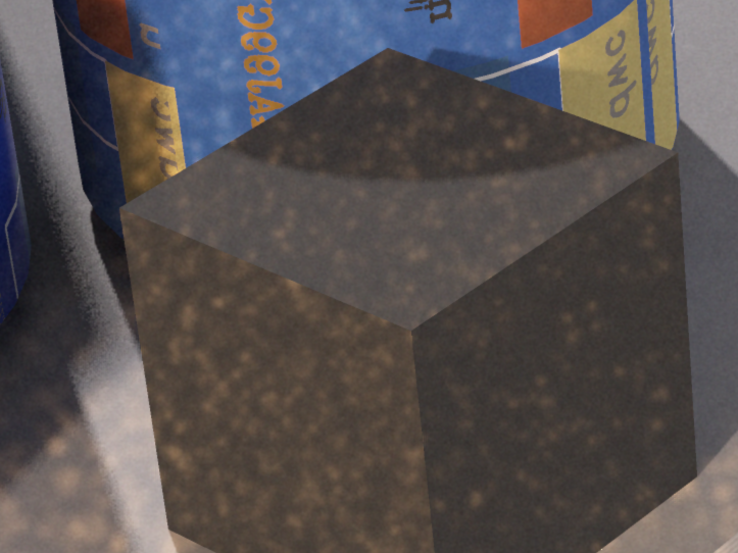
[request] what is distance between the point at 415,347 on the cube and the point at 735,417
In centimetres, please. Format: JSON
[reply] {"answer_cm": 7.1}
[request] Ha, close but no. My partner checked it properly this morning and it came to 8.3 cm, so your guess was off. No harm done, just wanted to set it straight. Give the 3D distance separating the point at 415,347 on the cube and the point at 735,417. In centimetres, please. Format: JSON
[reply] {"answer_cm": 8.3}
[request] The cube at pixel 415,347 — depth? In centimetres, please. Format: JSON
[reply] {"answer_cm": 46.1}
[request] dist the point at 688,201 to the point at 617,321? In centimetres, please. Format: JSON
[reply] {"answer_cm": 9.2}
